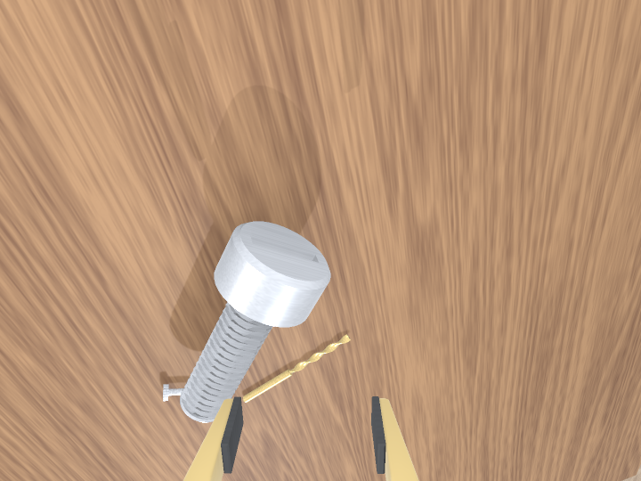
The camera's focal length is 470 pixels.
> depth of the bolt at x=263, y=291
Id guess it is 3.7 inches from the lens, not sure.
5.9 inches
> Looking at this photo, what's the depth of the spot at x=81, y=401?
8.1 inches
